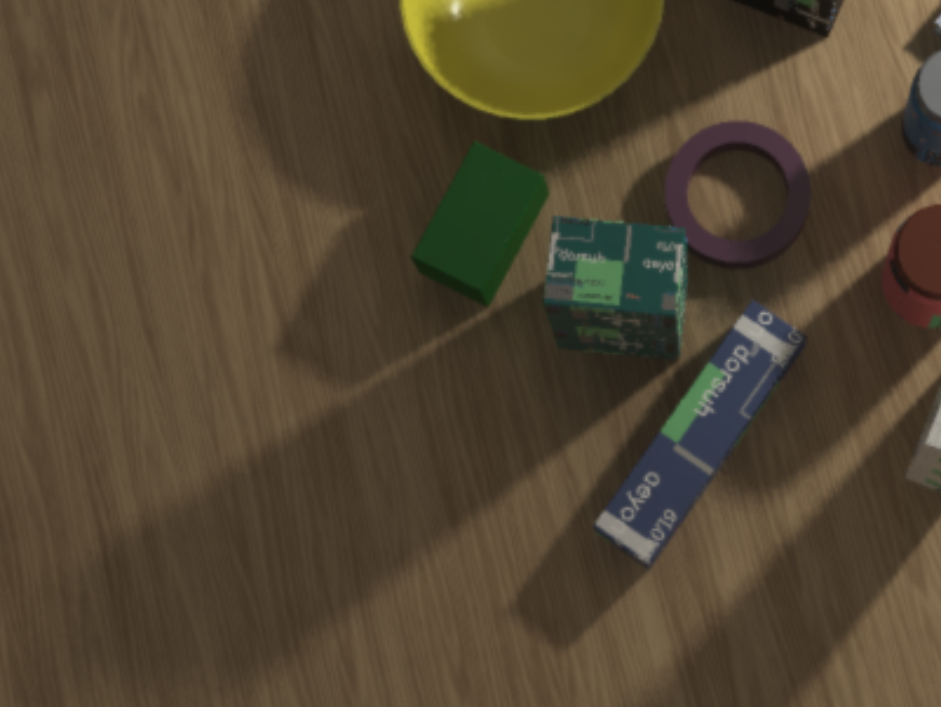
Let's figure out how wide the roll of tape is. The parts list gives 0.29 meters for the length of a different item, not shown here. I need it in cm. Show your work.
Depth ≈ 180.8 cm
Edge pixels: (665, 194), (808, 194)
Apparent size = 808 − 665 = 143 px
Focal length ≈ 2420 px
Actual size = depth × apparent size ÷ focal length = 180.8 × 143 ÷ 2420 = 10.7 cm
